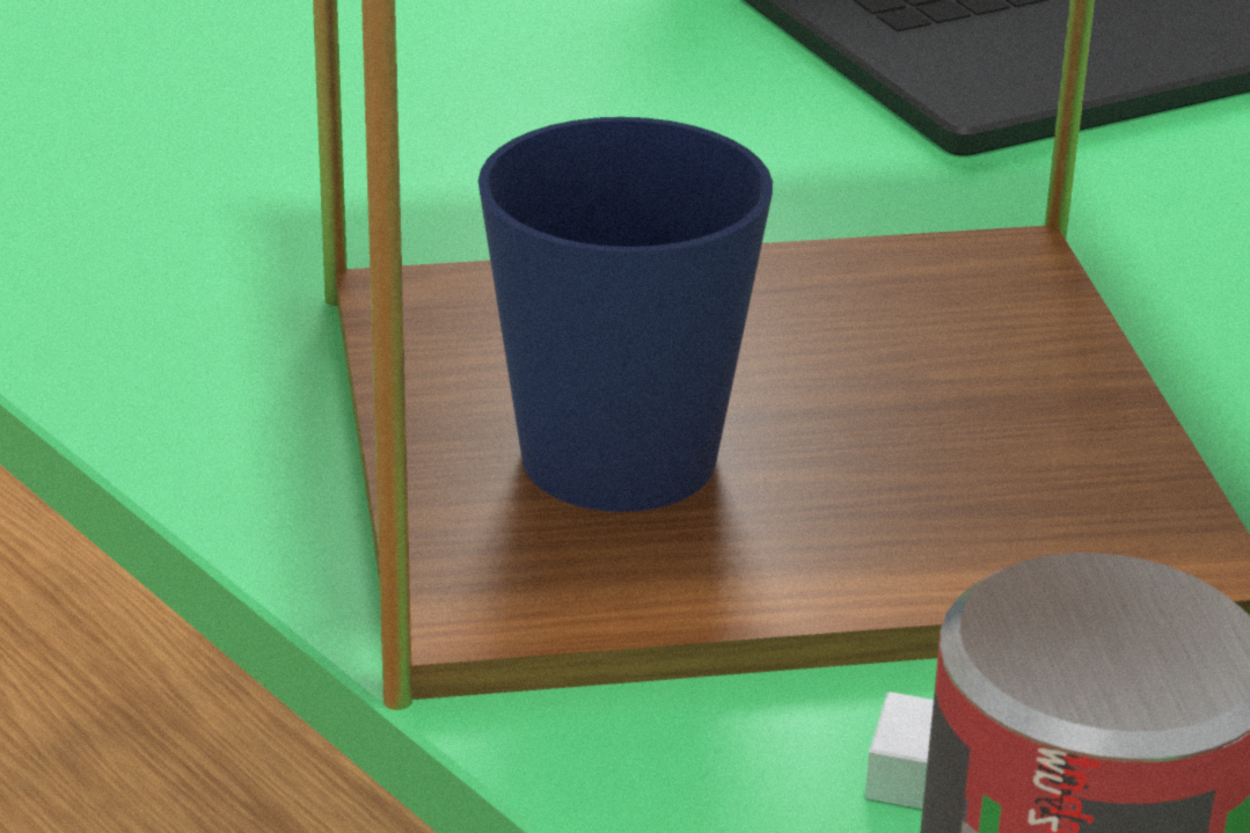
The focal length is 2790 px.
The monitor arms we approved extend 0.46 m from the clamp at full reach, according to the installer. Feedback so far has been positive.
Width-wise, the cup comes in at 0.073 m.
